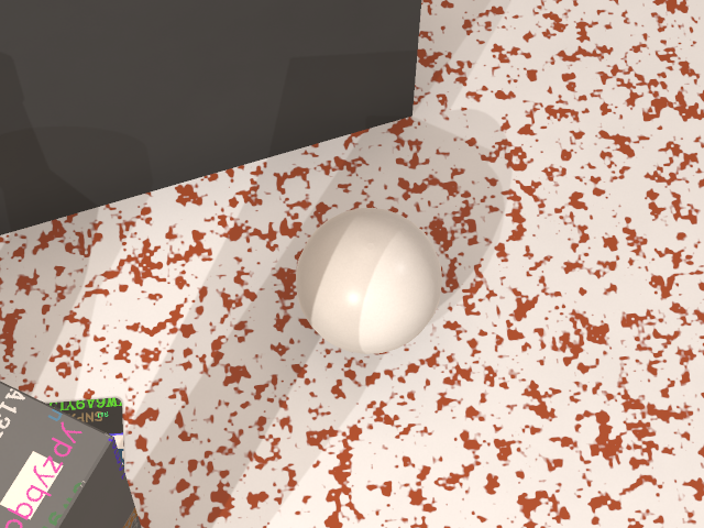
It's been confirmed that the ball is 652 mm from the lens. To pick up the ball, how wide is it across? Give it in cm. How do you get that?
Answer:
Depth = 65.2 cm, as given
Endpoints: (296, 281), (441, 281)
Apparent span = 441 - 296 = 145 px
Focal length ≈ 1710 px
Actual span = depth × apparent span / focal length = 65.2 × 145 / 1710 = 5.5 cm
